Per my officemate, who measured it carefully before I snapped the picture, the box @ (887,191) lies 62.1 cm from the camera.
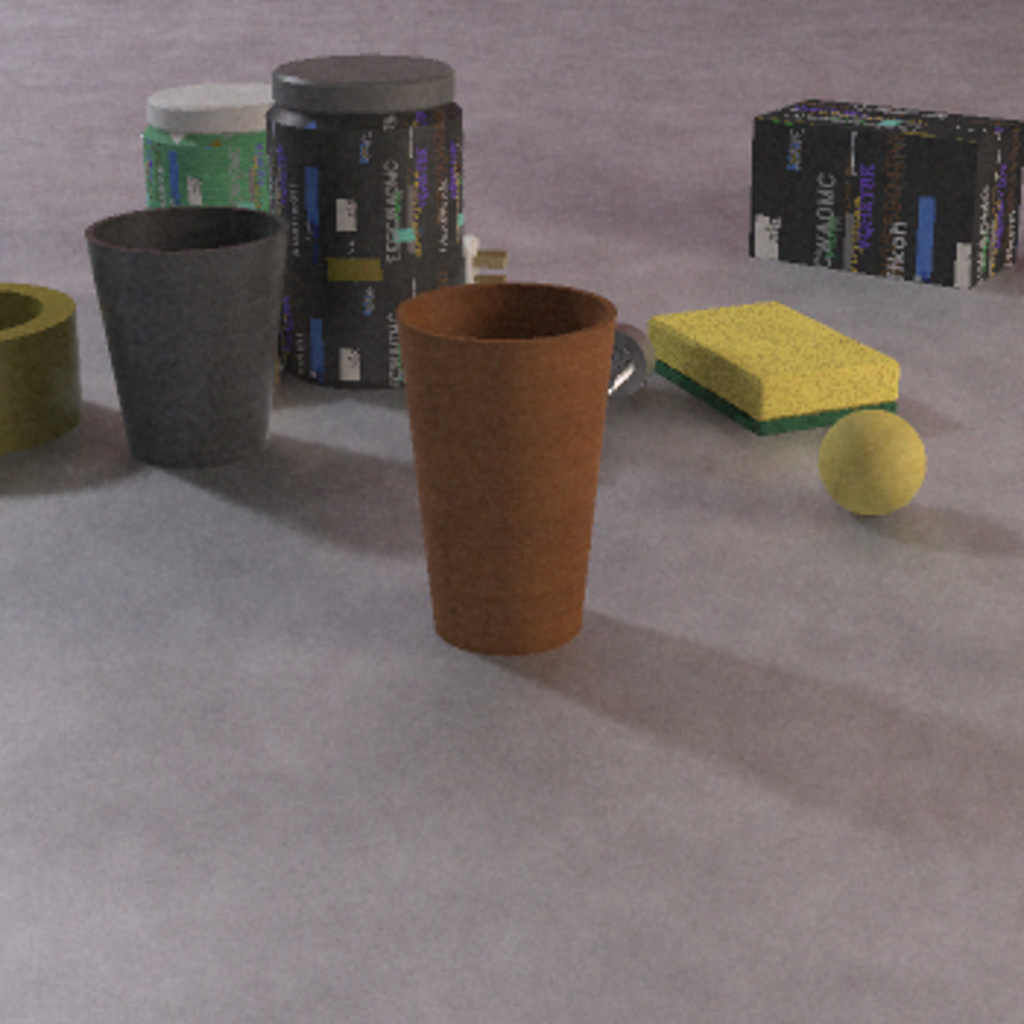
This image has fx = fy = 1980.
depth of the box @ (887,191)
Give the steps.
Depth ≈ 62.1 cm (given)
There's nothing to calculate: the depth is 62.1 cm.
